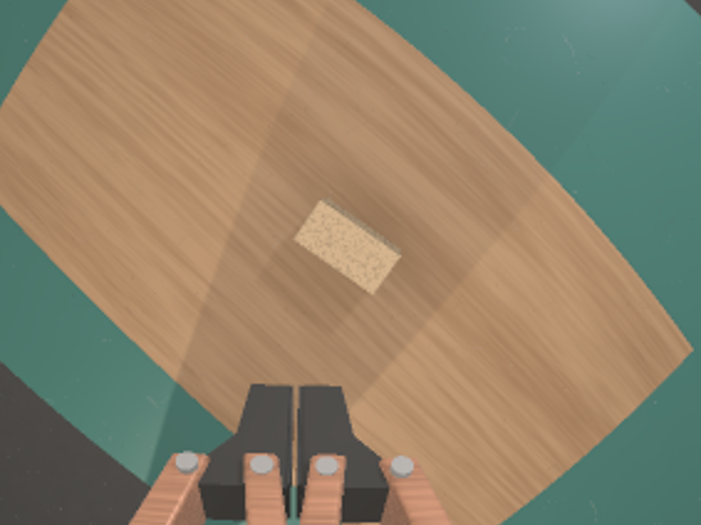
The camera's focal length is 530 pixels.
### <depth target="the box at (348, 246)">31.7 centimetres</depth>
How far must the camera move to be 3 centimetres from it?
28.7 centimetres

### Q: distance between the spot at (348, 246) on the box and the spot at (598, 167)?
17.9 centimetres

